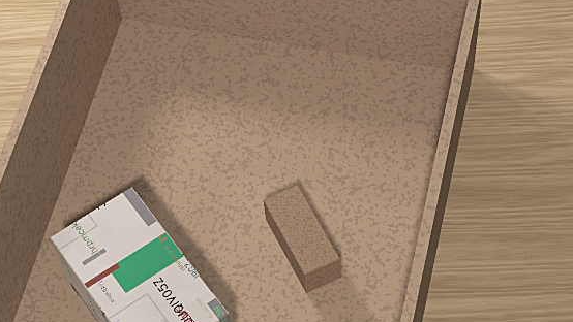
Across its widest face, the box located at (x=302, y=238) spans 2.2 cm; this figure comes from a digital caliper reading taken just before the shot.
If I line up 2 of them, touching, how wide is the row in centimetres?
4.4 cm
